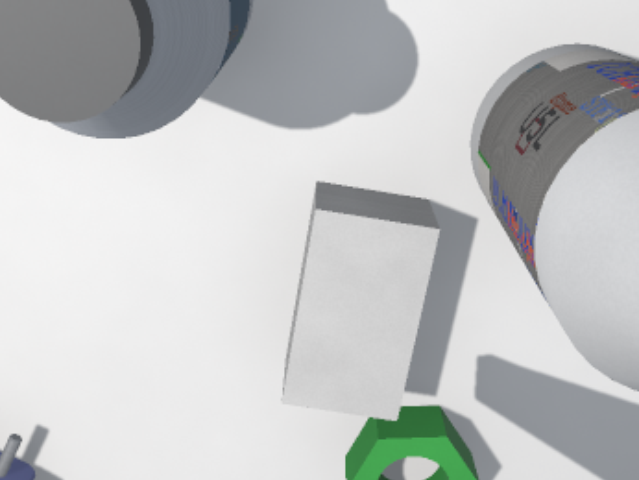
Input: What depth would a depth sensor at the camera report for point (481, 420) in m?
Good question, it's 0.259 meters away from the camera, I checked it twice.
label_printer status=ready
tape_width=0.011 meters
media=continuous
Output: 0.259 meters
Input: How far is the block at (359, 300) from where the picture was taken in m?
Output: 0.22 meters
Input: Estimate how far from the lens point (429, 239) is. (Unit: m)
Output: 0.215 meters
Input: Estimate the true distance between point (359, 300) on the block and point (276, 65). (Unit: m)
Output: 0.063 meters
